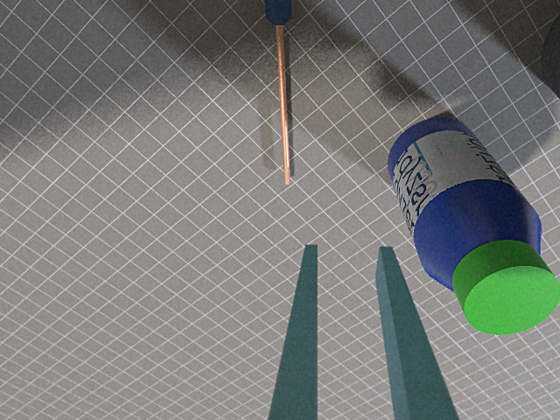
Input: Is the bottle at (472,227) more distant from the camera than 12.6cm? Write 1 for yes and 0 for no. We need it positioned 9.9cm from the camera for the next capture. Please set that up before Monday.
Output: 1
